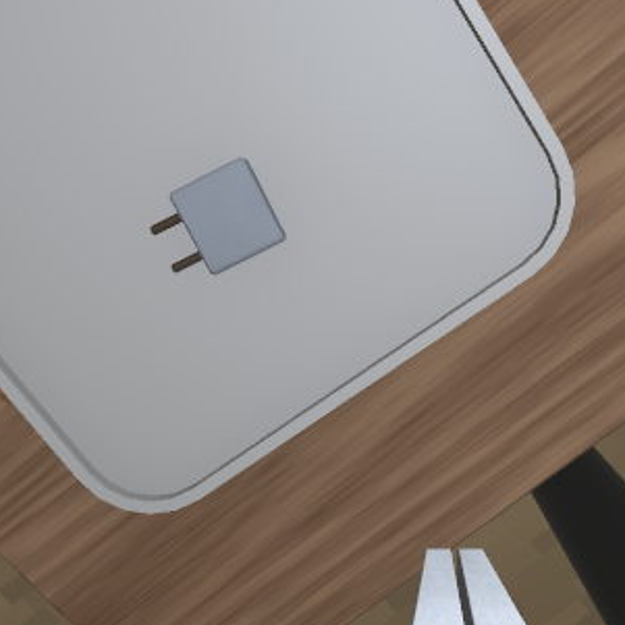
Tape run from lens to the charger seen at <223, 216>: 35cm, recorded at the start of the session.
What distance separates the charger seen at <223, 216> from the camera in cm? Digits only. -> 35
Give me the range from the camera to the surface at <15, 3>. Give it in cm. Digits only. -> 35.8
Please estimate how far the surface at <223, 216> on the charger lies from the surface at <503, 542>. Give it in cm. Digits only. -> 107.2
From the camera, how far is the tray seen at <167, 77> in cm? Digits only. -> 35.9
